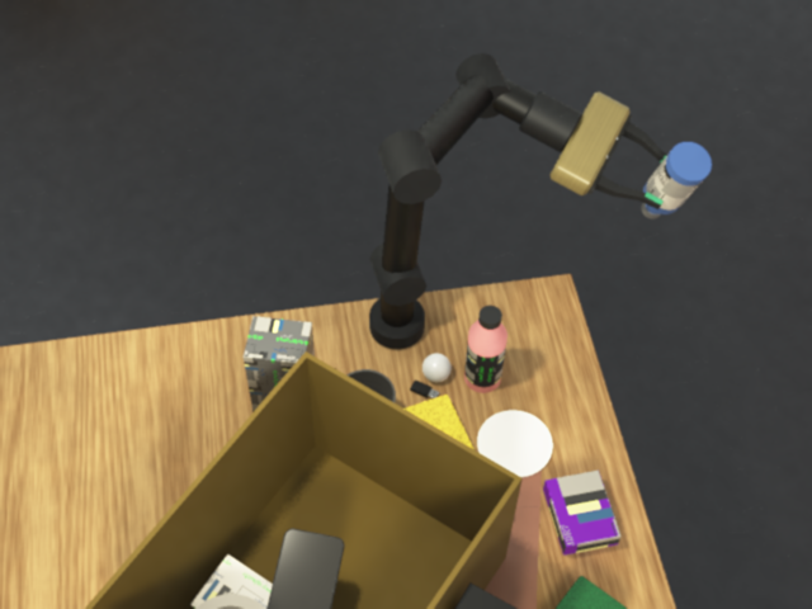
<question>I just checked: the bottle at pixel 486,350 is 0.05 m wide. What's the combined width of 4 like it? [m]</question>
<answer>0.2</answer>
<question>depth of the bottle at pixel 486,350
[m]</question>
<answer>1.59</answer>
